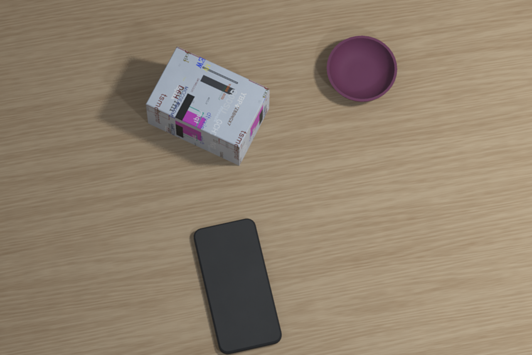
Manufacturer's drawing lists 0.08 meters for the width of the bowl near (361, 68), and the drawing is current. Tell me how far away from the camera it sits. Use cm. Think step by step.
Real span = 8.0 cm (your figure)
Opposite edges: (326, 68), (397, 68)
Apparent span = 397 - 326 = 71 px
Focal length ~ 2200 px
Distance = focal length * real span / apparent span = 2200 * 8.0 / 71 = 247.9 cm
